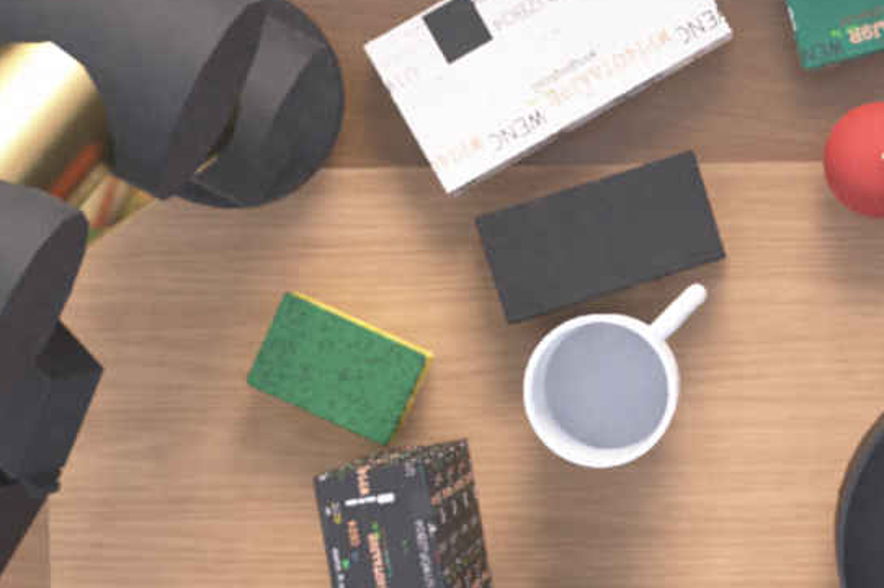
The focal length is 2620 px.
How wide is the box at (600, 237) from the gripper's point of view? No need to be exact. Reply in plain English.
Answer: Just about 6 centimeters.
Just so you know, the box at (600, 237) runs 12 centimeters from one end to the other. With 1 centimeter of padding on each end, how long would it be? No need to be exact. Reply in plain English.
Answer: That would be 14 centimeters.
